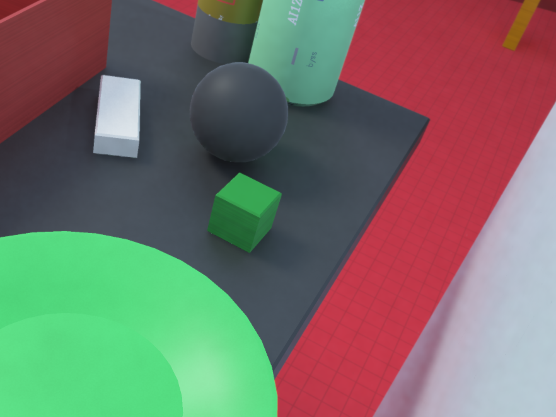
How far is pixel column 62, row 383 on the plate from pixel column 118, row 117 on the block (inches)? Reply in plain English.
In the real scene, pixel column 62, row 383 on the plate and pixel column 118, row 117 on the block are separated by 8.8 inches, point to point.
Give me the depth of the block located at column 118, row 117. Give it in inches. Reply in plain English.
The camera sees the block located at column 118, row 117 at a depth of 19 inches.
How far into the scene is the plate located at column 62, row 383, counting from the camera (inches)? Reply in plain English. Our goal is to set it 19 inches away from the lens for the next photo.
The plate located at column 62, row 383 has a depth from the camera of 12.6 inches.
